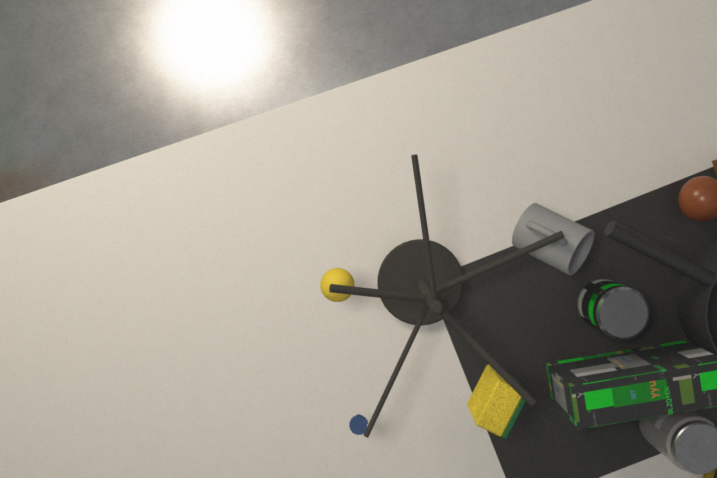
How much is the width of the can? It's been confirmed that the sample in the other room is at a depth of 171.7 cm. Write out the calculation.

Depth ≈ 117.8 cm
Opposite edges: (603, 332), (623, 285)
Apparent size = √((623 − 603)² + (332 − 285)²) = 51 px
Focal length ≈ 860 px
True size = depth × apparent size ÷ focal length = 117.8 × 51 ÷ 860 = 7.0 cm
